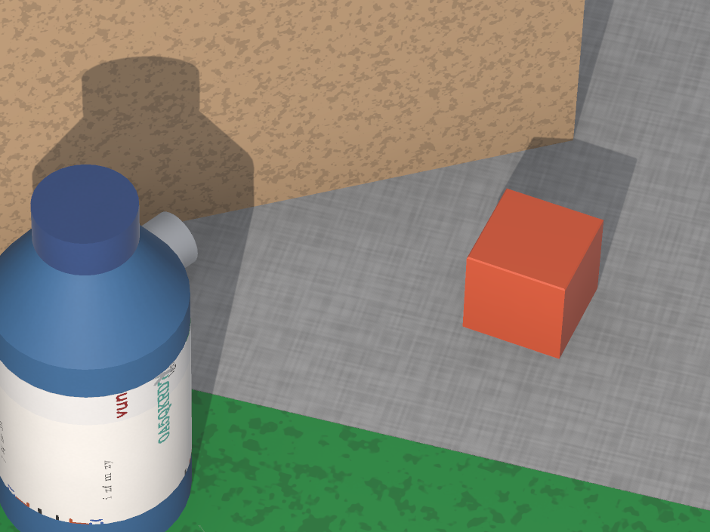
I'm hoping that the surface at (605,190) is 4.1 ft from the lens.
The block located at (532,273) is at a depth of 4.4 ft.
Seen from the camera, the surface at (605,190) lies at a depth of 4.6 ft.
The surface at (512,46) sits 4.5 ft from the camera.
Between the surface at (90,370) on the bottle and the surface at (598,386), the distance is 0.6 ft.
